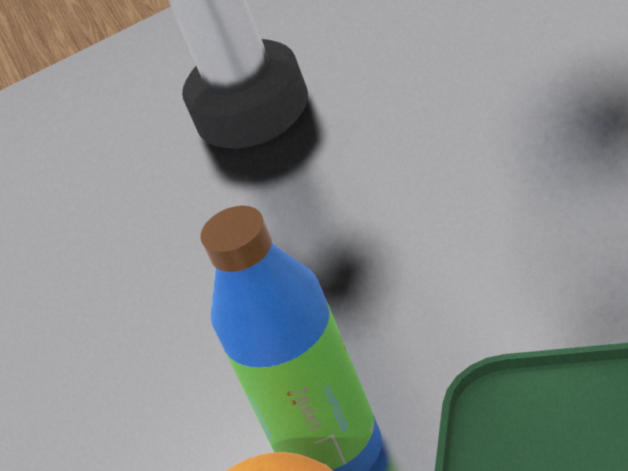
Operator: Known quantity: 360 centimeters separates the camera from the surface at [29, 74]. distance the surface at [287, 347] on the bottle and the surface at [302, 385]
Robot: I get 3.3 centimeters.
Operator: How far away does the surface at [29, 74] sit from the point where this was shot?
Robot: 360 centimeters from the camera.
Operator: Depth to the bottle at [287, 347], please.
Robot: The camera is 91.9 centimeters from the bottle at [287, 347].
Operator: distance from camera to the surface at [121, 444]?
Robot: The camera is 108.7 centimeters from the surface at [121, 444].
